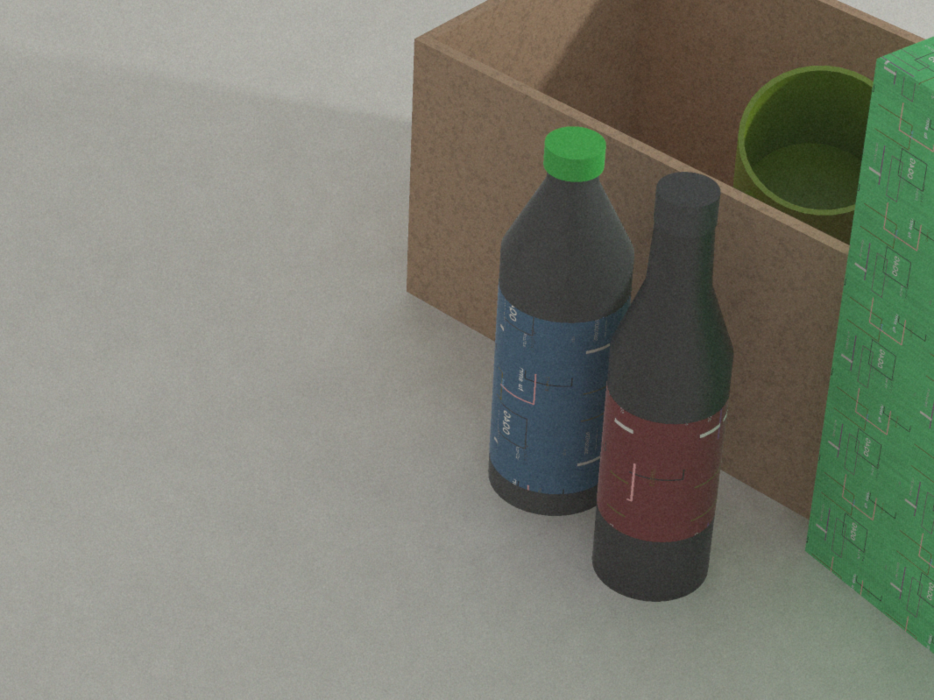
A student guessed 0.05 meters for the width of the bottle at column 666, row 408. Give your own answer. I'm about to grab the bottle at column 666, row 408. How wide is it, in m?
About 0.06 meters.
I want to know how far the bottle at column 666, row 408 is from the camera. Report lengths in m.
About 1.36 meters.
